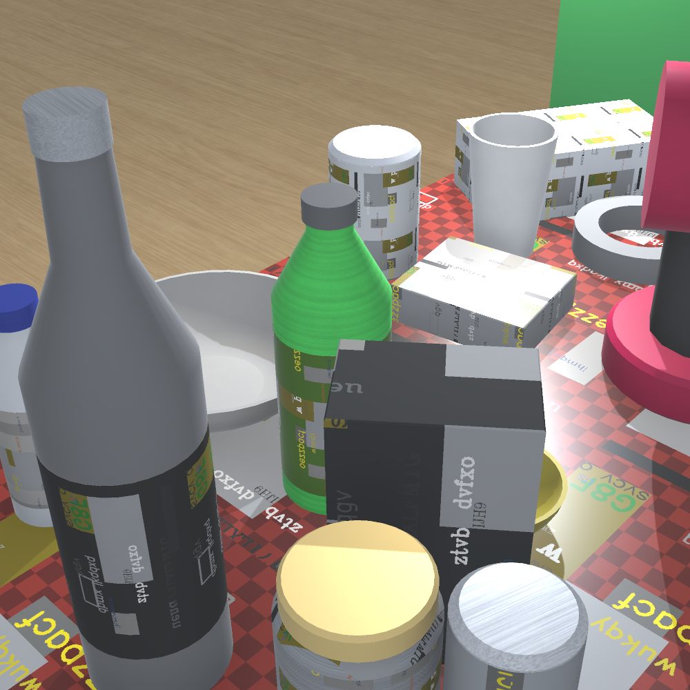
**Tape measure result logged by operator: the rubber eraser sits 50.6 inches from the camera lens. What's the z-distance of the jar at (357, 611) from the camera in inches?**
15.4

